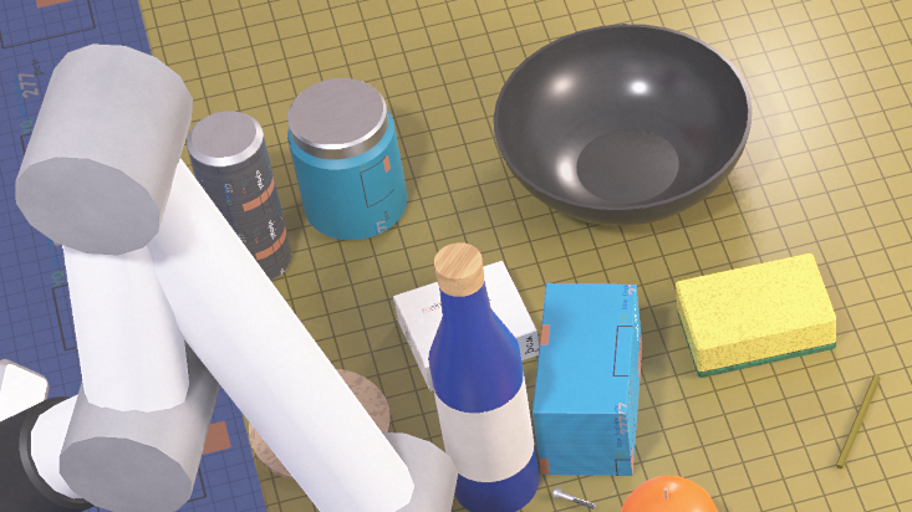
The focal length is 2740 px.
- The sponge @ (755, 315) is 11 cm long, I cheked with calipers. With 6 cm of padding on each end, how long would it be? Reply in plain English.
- It works out to 23 cm.
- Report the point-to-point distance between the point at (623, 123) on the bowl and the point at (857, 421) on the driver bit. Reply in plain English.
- Going straight from the point at (623, 123) on the bowl to the point at (857, 421) on the driver bit covers 35 cm.
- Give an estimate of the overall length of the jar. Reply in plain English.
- The true length of the jar, not its pixel size, is 12 cm.
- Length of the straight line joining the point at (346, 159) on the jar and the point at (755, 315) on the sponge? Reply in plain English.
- From the point at (346, 159) on the jar to the point at (755, 315) on the sponge it is 33 cm.
